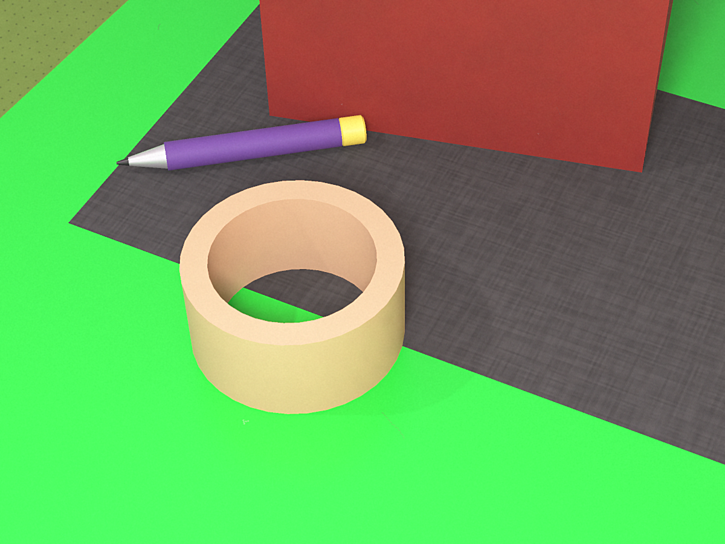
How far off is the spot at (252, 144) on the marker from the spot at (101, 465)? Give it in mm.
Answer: 200 mm
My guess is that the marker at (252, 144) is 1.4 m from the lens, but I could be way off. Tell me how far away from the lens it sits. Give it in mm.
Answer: 777 mm
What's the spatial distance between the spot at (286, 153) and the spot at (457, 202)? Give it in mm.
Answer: 94 mm
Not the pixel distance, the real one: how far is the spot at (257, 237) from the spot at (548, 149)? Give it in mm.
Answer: 168 mm
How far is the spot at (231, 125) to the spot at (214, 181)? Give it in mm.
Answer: 43 mm
